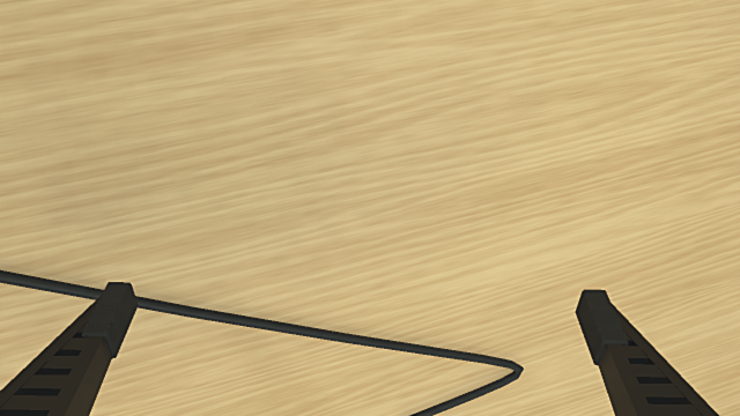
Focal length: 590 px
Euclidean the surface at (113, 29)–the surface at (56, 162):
37 mm
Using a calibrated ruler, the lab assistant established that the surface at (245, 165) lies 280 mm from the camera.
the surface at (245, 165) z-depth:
280 mm
